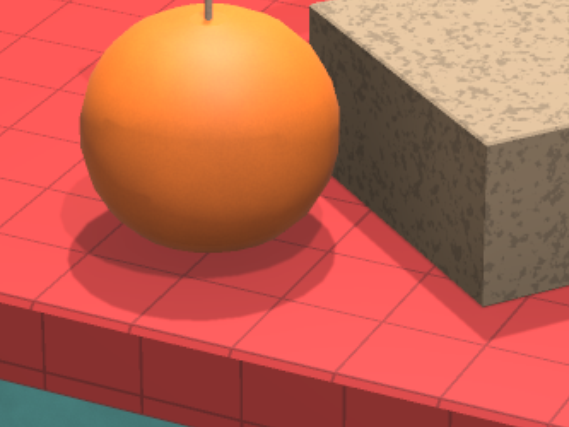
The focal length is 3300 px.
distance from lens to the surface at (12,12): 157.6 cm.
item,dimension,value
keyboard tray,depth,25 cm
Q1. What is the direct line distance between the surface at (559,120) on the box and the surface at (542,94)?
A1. 2.4 cm

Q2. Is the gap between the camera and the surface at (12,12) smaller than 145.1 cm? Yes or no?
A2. no

